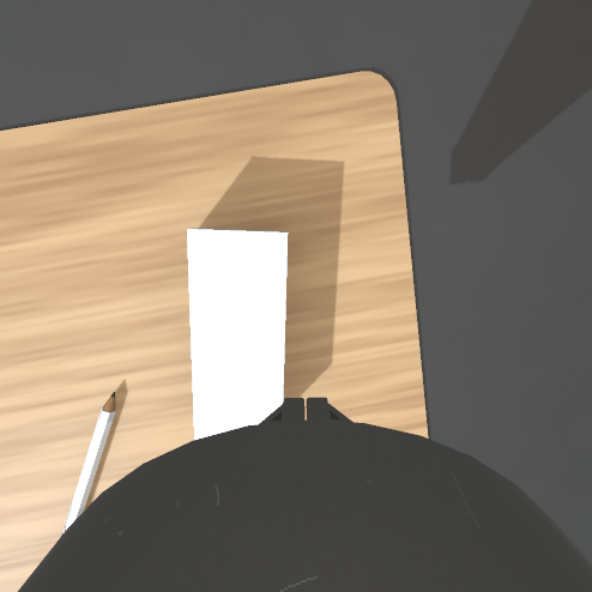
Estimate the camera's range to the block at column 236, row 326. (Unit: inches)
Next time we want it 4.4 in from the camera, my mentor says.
6.1

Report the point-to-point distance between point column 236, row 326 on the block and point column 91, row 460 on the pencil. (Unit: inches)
4.4

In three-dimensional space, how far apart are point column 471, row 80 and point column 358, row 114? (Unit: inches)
2.1

